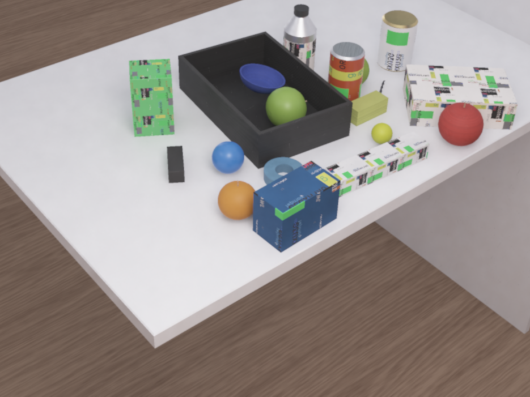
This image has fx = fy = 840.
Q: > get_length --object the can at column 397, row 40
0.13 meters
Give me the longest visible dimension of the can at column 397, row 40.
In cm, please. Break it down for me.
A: True size = 13.0 cm (from the question)
No estimate is needed, so the answer is 13.0 cm.
